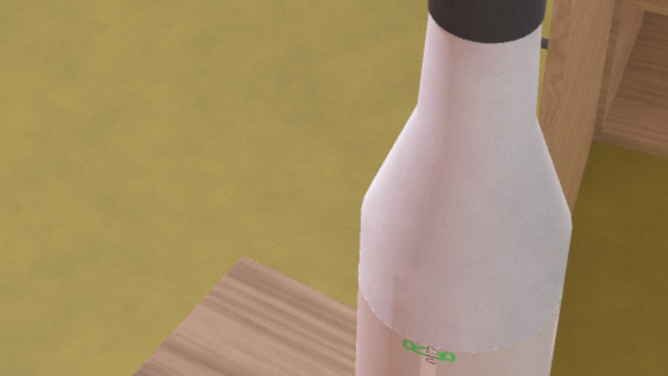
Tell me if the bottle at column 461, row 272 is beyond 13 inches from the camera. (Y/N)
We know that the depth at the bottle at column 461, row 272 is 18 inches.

Y

